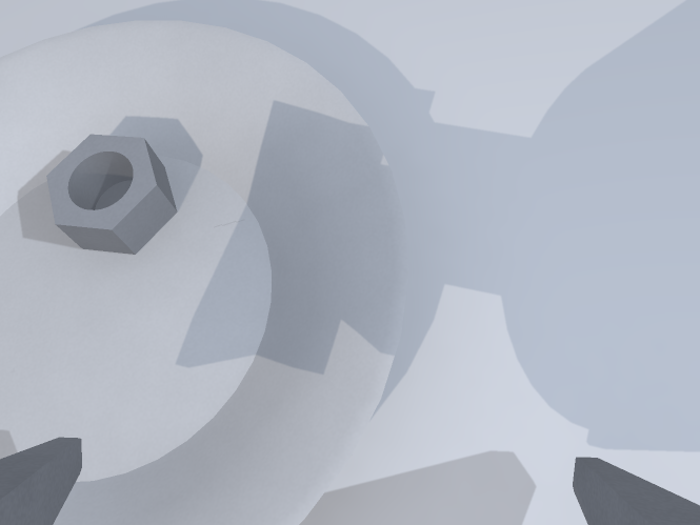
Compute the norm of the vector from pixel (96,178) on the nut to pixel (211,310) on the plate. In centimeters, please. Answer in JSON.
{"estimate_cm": 4.8}
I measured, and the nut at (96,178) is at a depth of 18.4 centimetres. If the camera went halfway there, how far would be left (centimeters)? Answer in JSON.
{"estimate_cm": 9.2}
